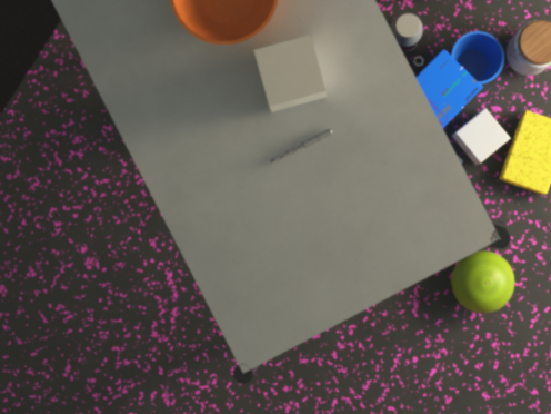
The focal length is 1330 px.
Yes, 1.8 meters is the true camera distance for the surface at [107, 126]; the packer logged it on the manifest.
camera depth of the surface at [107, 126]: 1.8 meters
